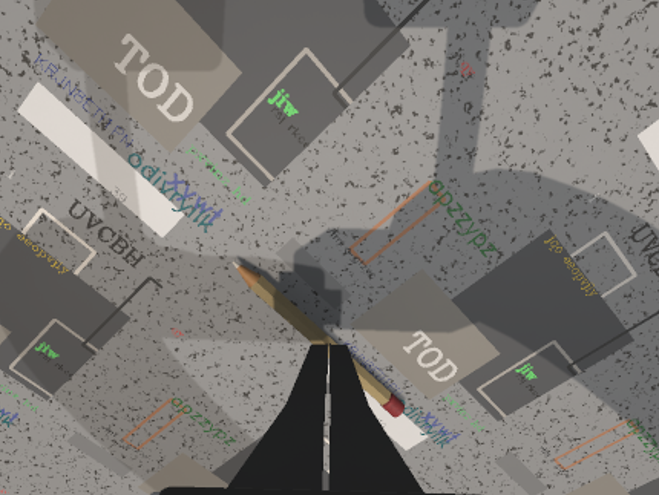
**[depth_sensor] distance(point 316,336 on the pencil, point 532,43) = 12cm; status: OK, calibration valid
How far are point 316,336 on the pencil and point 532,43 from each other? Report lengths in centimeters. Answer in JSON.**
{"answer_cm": 12}

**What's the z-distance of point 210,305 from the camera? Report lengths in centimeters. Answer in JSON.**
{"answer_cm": 15.1}

